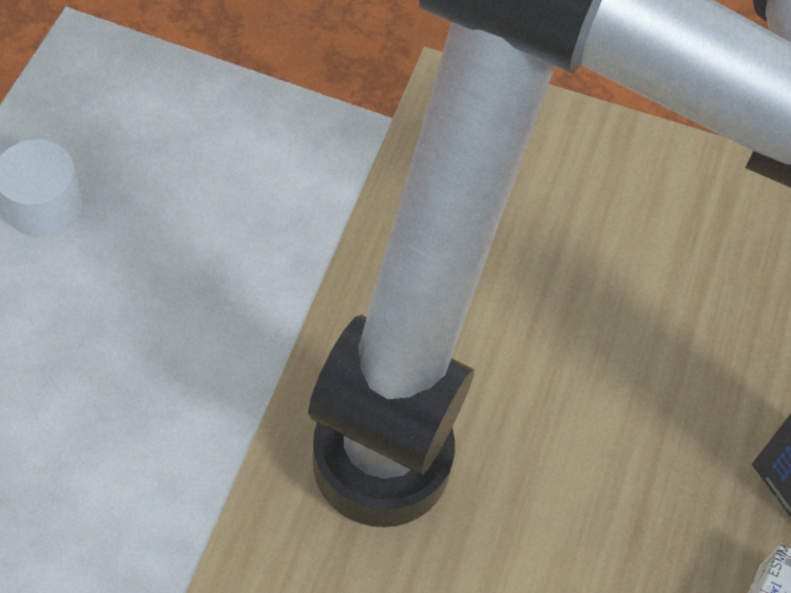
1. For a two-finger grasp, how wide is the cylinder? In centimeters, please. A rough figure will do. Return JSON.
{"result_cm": 5}
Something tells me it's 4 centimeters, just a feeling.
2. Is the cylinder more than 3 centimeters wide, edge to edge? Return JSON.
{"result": true}
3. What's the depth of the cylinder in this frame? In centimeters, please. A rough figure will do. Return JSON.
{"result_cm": 80}
